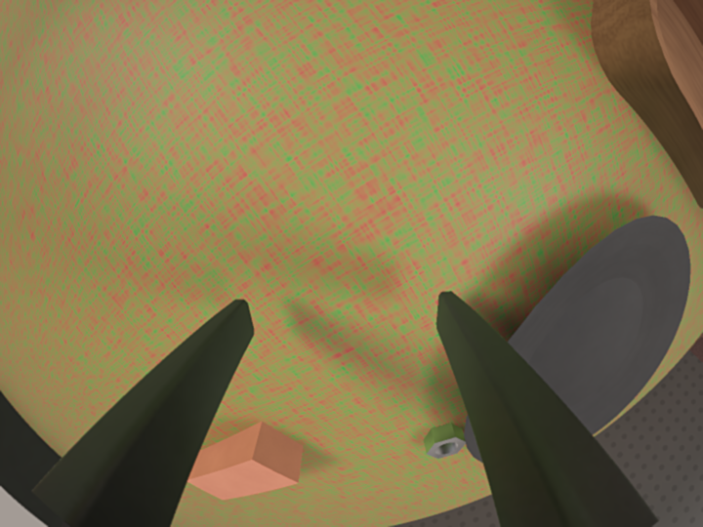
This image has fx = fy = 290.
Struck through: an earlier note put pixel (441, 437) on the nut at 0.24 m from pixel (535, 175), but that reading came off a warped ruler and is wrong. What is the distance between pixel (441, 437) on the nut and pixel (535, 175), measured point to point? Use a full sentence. As the crow flies, pixel (441, 437) on the nut to pixel (535, 175) is 0.17 m.
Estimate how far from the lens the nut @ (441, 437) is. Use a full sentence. The nut @ (441, 437) is at a depth of 0.164 m.
